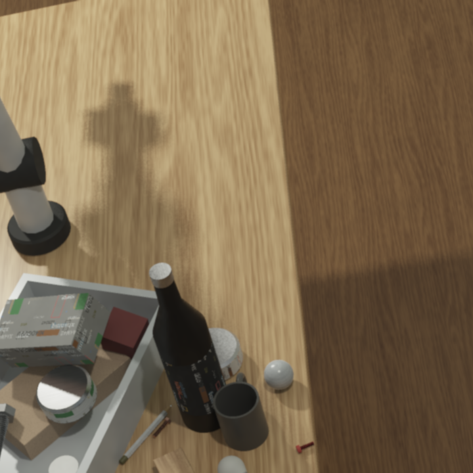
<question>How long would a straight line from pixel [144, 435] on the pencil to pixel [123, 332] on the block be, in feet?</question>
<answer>About 0.5ft</answer>
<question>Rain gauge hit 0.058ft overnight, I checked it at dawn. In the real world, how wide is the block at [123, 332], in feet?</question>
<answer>About 0.2ft</answer>
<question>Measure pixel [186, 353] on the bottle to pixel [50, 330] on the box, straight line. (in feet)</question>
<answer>About 0.8ft</answer>
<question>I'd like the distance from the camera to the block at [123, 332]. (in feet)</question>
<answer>About 7.5ft</answer>
